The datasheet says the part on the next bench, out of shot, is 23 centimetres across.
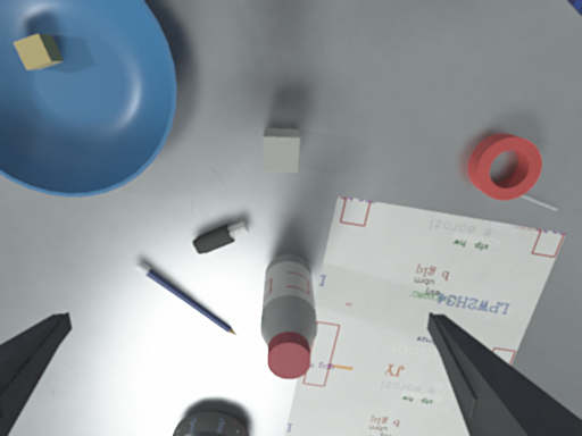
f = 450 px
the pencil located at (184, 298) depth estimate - 41.5 centimetres
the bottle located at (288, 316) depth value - 32 centimetres
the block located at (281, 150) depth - 34 centimetres
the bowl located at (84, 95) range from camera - 35.6 centimetres
